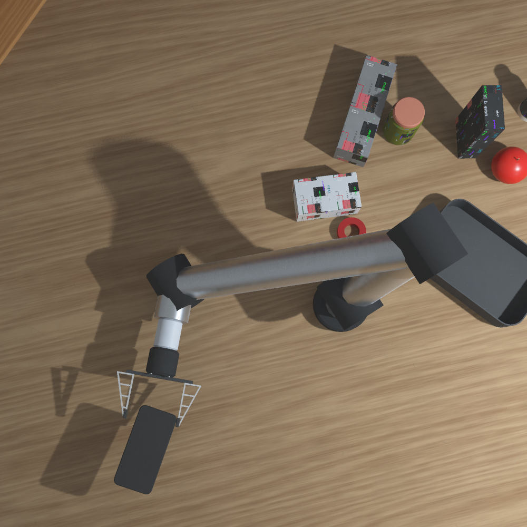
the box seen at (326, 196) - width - 0.08m.
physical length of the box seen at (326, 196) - 0.13m.
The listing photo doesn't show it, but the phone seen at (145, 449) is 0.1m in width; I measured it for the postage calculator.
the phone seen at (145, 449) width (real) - 0.1m.
